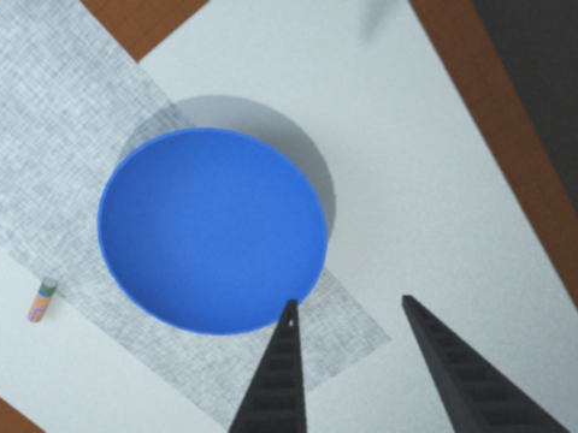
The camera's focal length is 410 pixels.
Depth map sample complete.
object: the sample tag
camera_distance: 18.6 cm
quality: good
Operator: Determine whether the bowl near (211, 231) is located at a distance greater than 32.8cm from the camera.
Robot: Yes.
